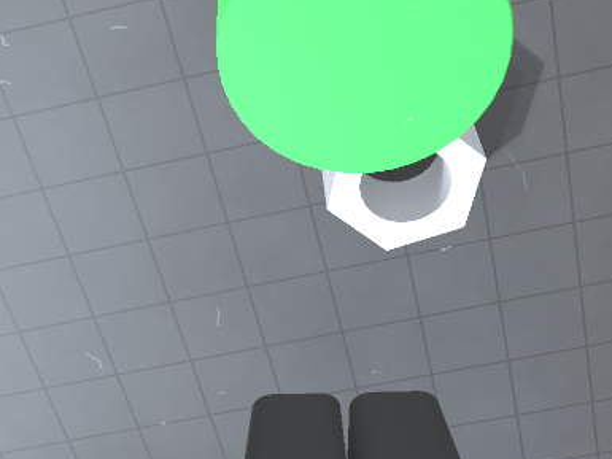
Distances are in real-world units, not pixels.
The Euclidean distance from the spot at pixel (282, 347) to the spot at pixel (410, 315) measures 4.2 centimeters.
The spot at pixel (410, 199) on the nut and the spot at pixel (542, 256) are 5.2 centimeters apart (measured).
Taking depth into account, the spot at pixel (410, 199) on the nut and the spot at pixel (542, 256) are 5.2 centimeters apart.
